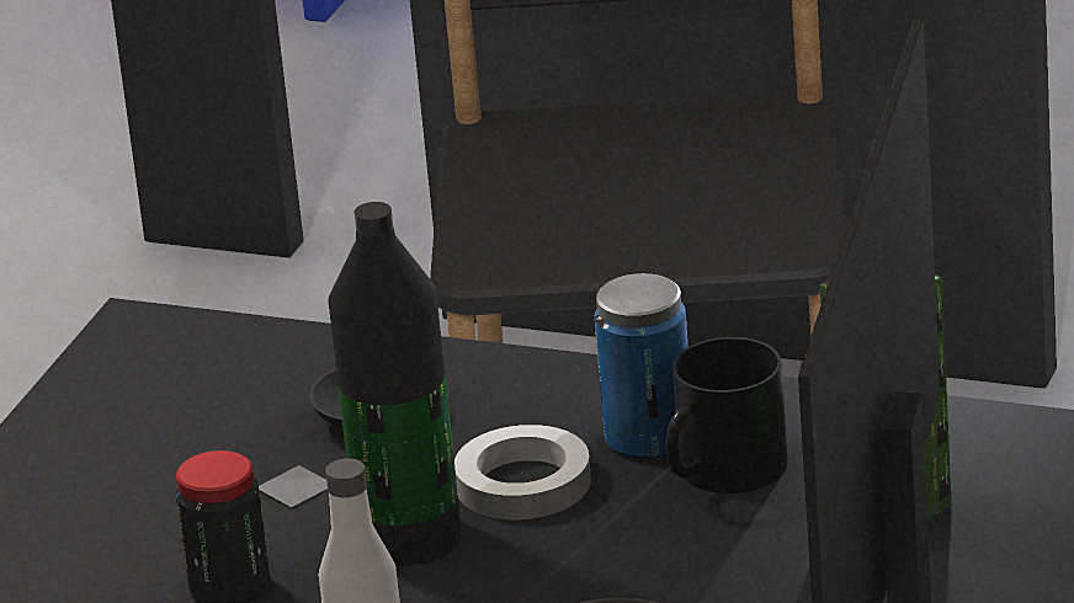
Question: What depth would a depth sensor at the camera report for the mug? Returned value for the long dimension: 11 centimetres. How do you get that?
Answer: Actual span: about 11.0 cm (as stated)
Edges: (727, 337), (727, 492)
Span in the image = 492 - 337 = 155 px
Focal length: about 4940 px
Depth = focal length * actual span / span in the image = 4940 * 11.0 / 155 = 350.6 cm
